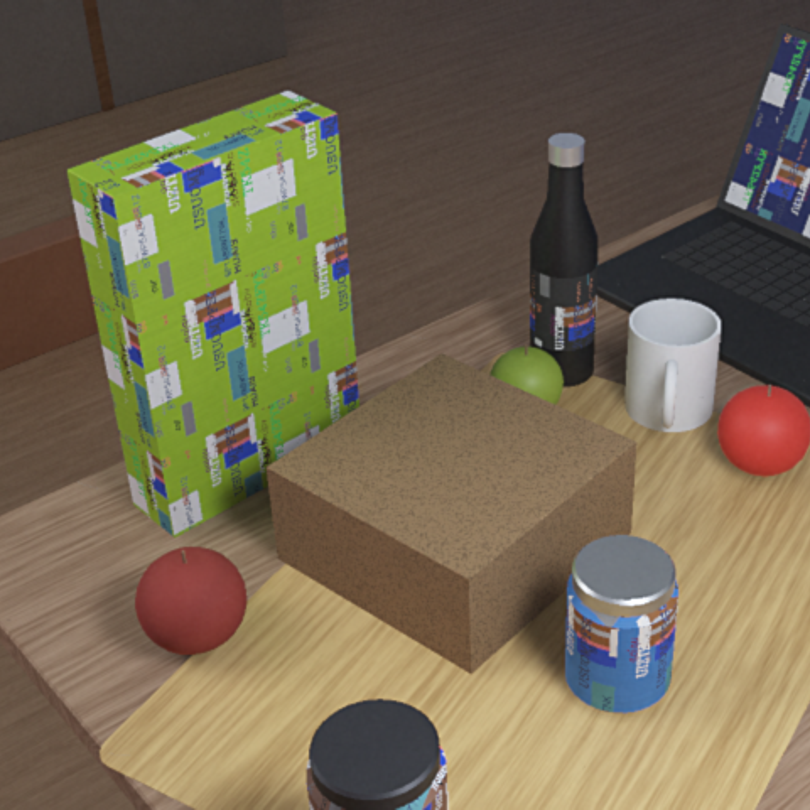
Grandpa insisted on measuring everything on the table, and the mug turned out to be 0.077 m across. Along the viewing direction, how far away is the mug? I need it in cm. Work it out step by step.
Actual span ≈ 7.7 cm (your figure)
Edges: (626, 363), (716, 367)
Span in the image = √((716 − 626)² + (367 − 363)²) = 90 px
Focal length ≈ 1440 px
Depth = focal length × actual span / span in the image = 1440 × 7.7 / 90 = 123.2 cm
